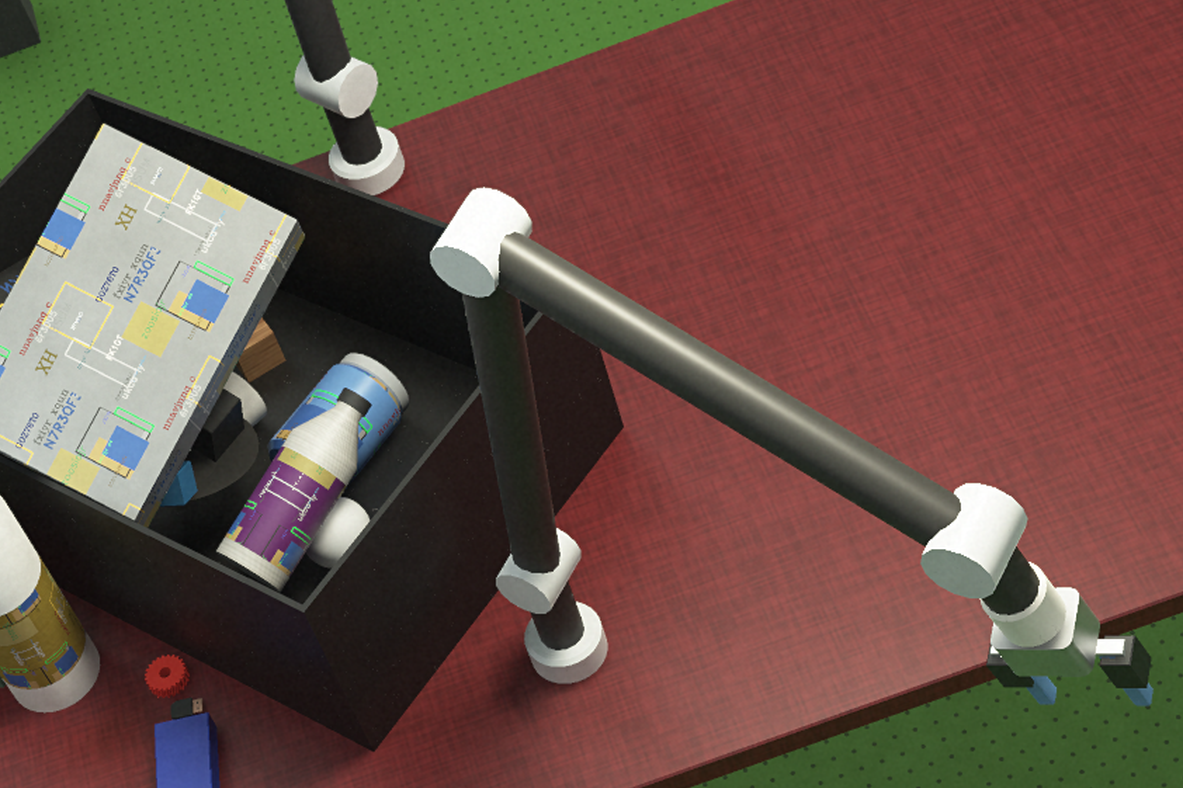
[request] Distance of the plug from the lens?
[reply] ~2.38 m
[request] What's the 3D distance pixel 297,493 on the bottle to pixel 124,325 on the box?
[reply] ~0.21 m
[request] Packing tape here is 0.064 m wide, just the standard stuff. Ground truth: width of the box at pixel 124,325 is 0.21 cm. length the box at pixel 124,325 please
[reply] ~0.3 m
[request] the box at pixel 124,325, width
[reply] Roughly 0.21 m. The 0.21 cm figure must have the wrong number or unit.
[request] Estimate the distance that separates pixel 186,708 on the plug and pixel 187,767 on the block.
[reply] ~0.08 m
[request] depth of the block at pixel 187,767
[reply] ~2.31 m
